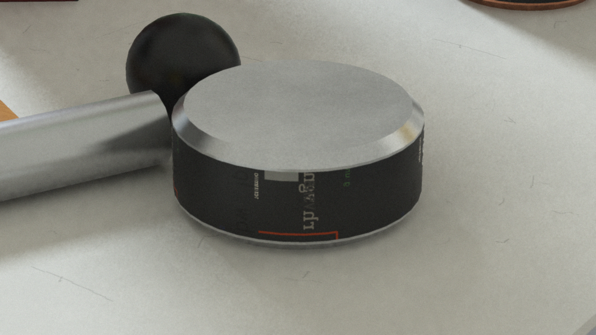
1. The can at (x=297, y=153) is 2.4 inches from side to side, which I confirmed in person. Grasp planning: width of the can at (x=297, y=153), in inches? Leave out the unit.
2.4
